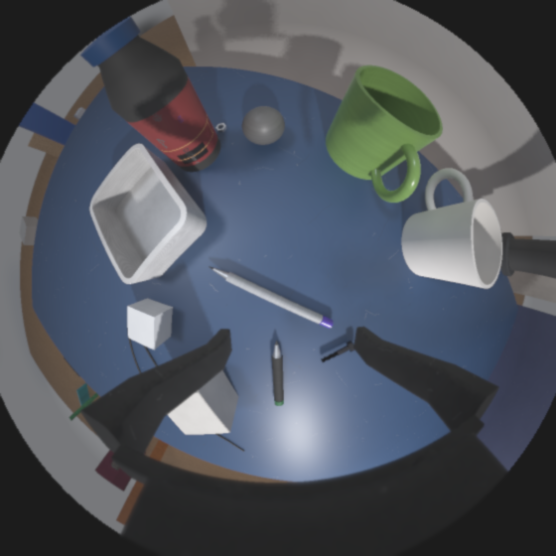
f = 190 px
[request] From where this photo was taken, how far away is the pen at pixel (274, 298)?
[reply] Around 16.4cm.
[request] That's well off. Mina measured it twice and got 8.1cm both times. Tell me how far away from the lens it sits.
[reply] 8.1cm.
